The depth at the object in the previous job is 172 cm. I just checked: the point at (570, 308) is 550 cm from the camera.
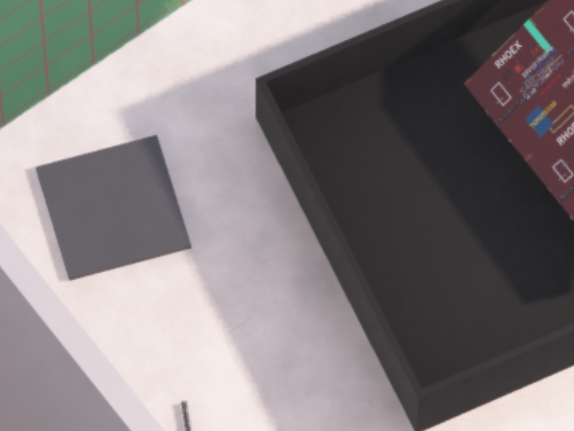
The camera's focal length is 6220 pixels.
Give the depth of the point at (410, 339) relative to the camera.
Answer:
549 cm.
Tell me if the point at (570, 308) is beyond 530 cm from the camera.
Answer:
Yep.
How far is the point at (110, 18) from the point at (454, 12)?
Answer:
78 cm.
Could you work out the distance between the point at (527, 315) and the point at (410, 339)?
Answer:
11 cm.
